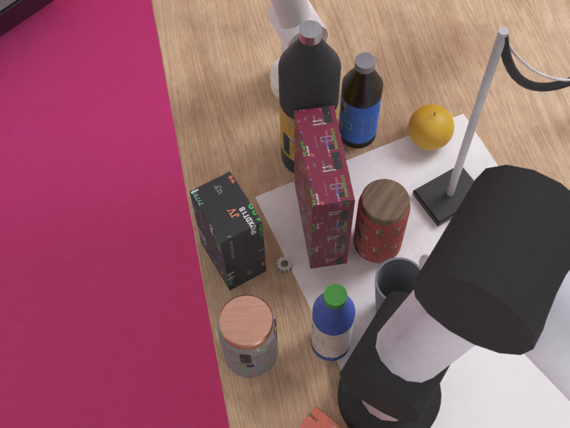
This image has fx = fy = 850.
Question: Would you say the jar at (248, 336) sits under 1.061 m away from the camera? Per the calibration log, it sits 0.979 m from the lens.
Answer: Yes

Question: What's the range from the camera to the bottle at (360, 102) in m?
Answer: 1.134 m

